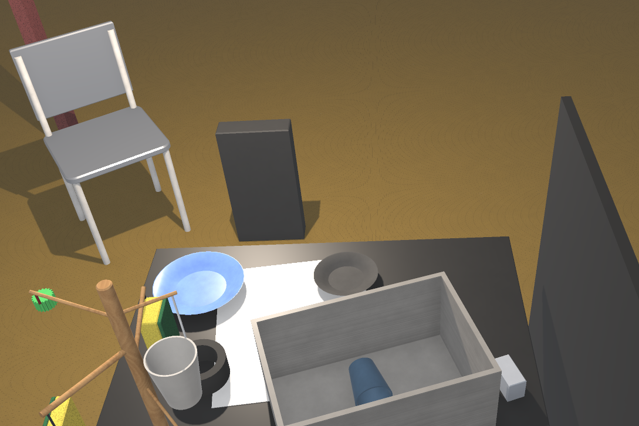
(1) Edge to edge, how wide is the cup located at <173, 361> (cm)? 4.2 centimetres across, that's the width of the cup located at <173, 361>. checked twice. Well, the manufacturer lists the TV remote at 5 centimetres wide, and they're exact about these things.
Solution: It's 4.2 centimeters.
